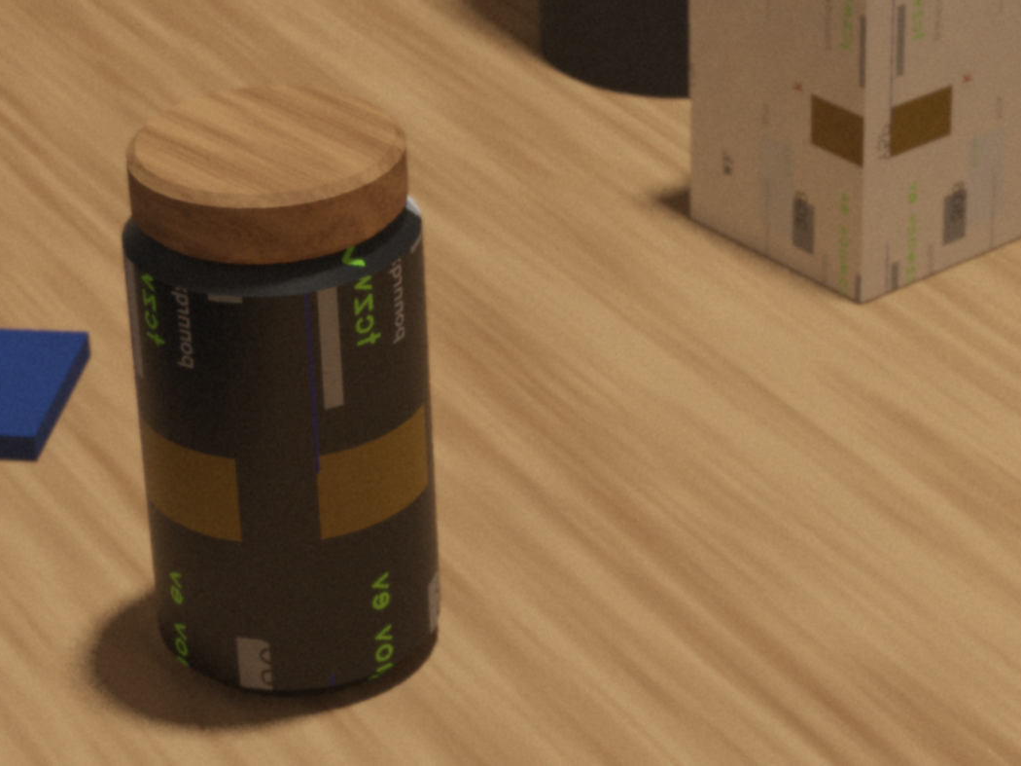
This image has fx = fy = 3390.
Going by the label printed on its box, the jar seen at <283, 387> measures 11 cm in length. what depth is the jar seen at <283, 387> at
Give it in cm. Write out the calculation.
Physical span = 11.0 cm, as given
Edge pixels: (264, 85), (295, 696)
Span in pixels = √((295 - 264)² + (696 - 85)²) = 612 px
Distance from the camera = focal length × physical span / span in pixels = 3390 × 11.0 / 612 = 60.9 cm
